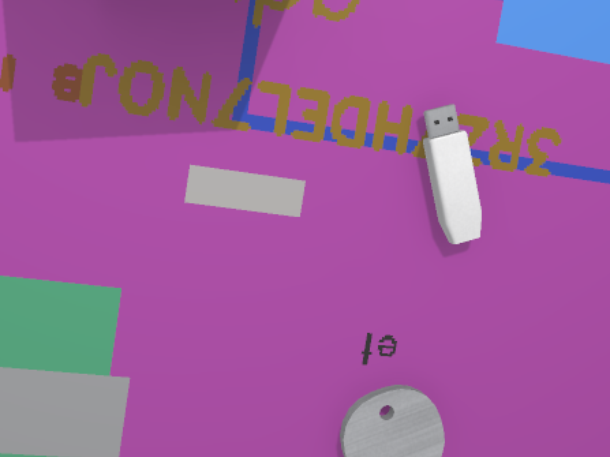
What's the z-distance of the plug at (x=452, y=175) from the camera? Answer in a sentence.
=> The plug at (x=452, y=175) is at a depth of 20.3 cm.
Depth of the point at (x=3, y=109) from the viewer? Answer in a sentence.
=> The camera is separated from the point at (x=3, y=109) by 18.1 cm.
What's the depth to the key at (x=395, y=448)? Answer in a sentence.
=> The camera depth at the key at (x=395, y=448) is 21.4 cm.
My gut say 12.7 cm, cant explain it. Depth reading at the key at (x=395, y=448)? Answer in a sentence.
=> The camera is separated from the key at (x=395, y=448) by 21.4 cm.
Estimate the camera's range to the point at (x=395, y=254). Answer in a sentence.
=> The camera sees the point at (x=395, y=254) at a depth of 20.9 cm.
